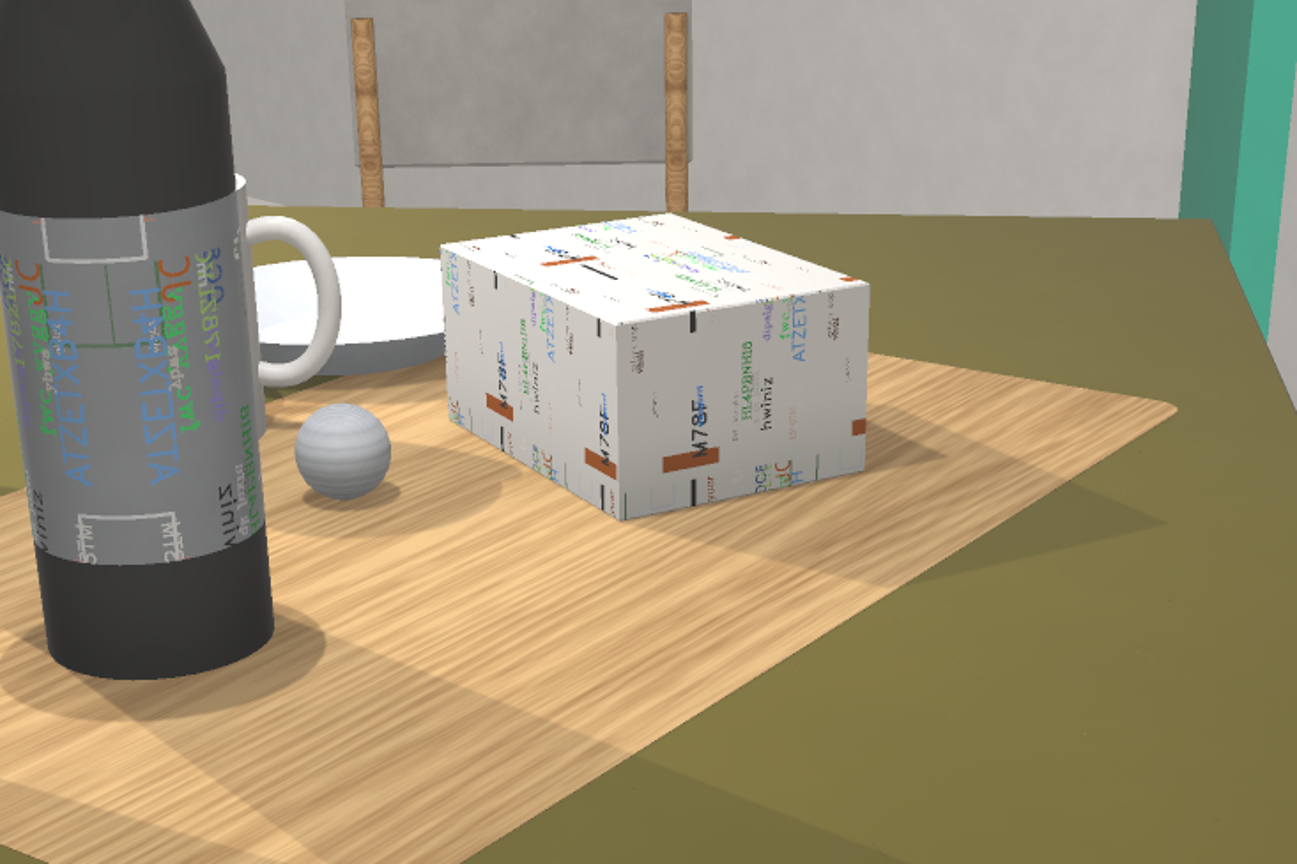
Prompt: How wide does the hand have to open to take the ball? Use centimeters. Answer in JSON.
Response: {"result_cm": 3.6}

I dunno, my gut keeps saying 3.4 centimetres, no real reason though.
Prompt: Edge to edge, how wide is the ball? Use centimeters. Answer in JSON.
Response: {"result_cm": 3.6}

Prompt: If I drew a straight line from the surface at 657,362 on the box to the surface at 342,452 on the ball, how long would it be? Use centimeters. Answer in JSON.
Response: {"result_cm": 12.7}

